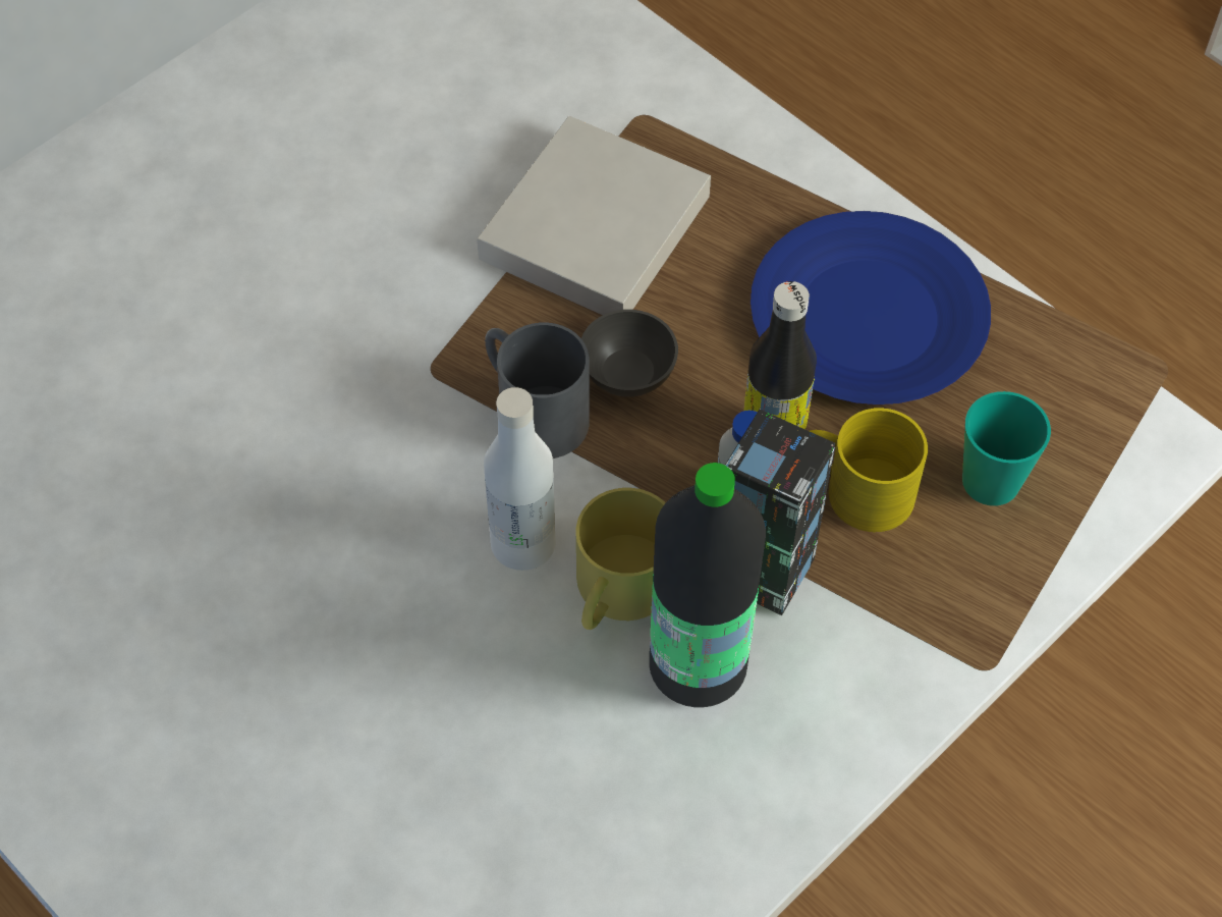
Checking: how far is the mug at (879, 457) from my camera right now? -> 1.93m
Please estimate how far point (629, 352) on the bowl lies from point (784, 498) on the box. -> 0.36m
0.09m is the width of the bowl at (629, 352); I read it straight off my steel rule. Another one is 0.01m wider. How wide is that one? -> 0.1m
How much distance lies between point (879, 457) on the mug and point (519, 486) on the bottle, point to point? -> 0.38m
